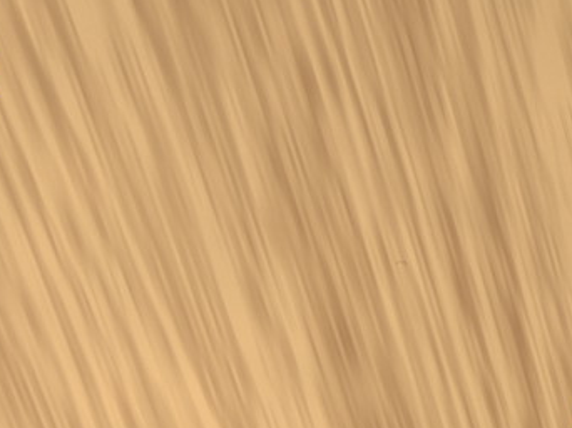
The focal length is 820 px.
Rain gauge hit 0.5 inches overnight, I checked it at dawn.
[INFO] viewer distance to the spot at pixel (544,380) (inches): 9.8
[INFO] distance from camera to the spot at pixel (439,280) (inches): 9.4
